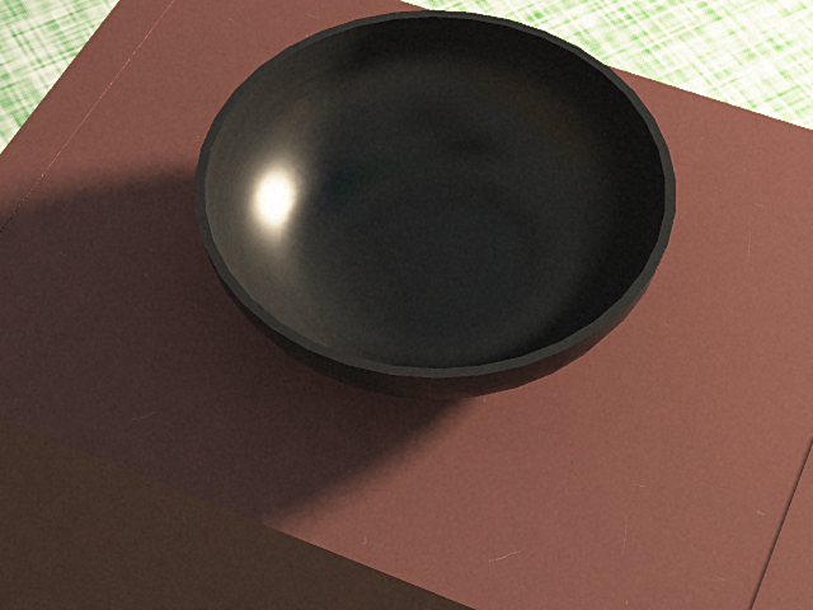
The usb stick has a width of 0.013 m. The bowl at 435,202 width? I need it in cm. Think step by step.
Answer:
Distance from the camera ≈ 51.0 cm
Edge pixels: (196, 205), (675, 205)
Apparent size = 675 − 196 = 479 px
Focal length ≈ 1800 px
Real size = distance from the camera × apparent size / focal length = 51.0 × 479 / 1800 = 13.6 cm
